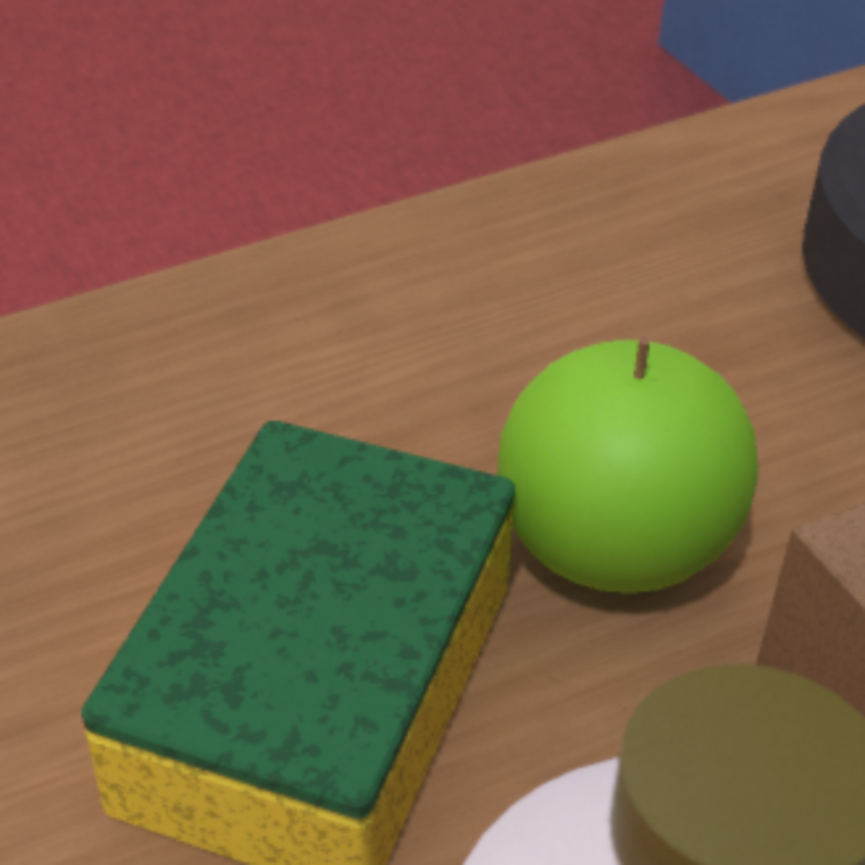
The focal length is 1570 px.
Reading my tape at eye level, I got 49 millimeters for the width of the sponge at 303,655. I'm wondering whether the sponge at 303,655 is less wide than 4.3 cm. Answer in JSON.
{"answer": false}
